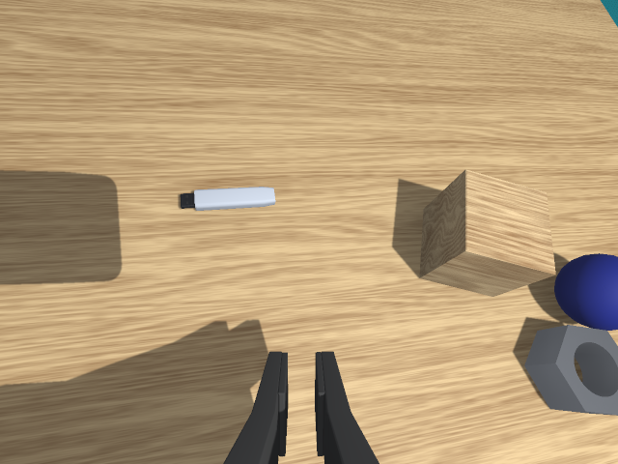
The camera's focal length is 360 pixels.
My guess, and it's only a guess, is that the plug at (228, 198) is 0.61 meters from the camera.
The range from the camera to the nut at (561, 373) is 0.167 meters.
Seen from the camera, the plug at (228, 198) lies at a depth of 0.185 meters.
